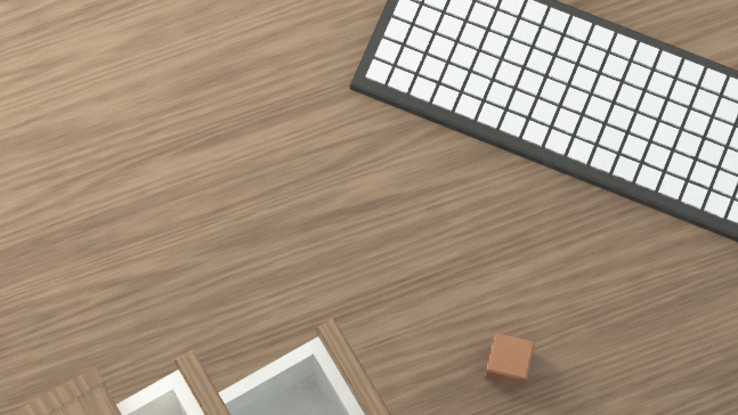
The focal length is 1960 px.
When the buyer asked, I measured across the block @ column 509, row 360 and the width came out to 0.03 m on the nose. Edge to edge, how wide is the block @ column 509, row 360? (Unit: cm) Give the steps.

Real span ≈ 3.0 cm, as given
There's nothing to calculate: the width is 3.0 cm.
